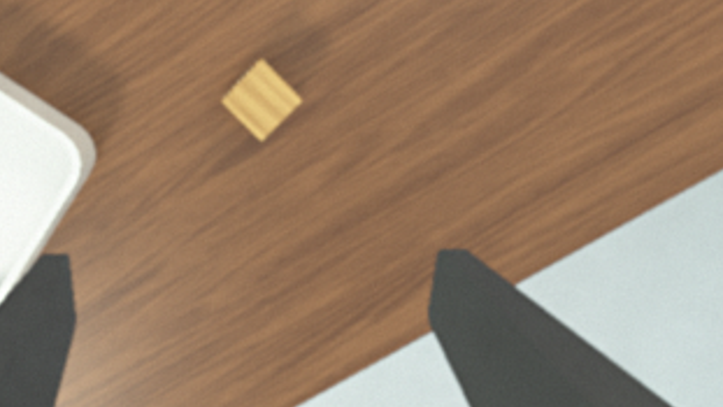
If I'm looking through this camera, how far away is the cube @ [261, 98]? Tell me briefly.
Approximately 403 mm.
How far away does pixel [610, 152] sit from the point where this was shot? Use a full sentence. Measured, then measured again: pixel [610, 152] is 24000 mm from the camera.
I think there's been a mix-up: it looks like 500 mm, not 24000 mm.
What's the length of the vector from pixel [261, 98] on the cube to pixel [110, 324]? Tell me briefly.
Approximately 213 mm.
